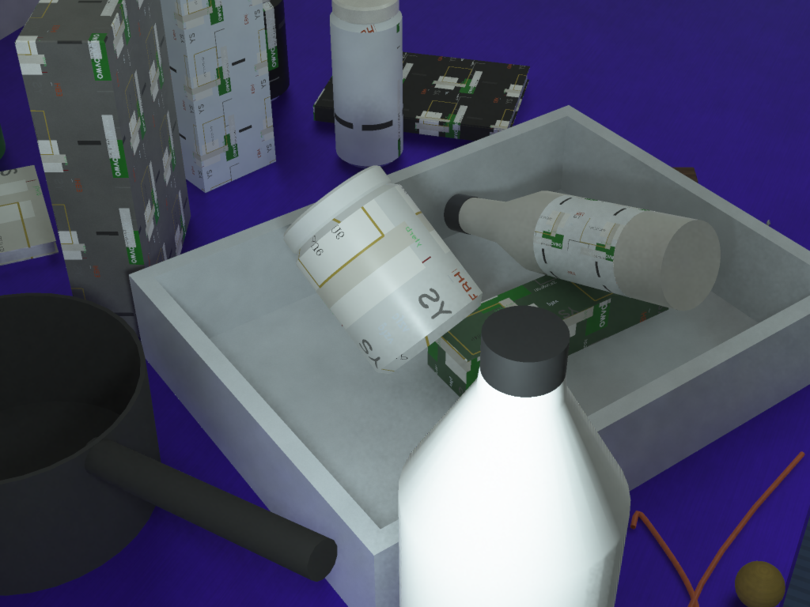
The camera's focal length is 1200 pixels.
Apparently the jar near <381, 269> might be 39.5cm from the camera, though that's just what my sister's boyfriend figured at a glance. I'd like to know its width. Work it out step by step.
Depth ≈ 74.6 cm
Opposite edges: (326, 195), (435, 340)
Size in pixels = √((435 - 326)² + (340 - 195)²) = 181 px
Real size = depth × size in pixels / focal length = 74.6 × 181 / 1200 = 11.3 cm
